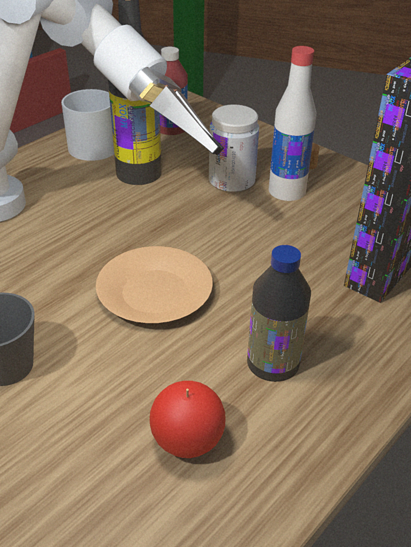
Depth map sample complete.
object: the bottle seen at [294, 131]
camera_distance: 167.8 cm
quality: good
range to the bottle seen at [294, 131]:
167.8 cm
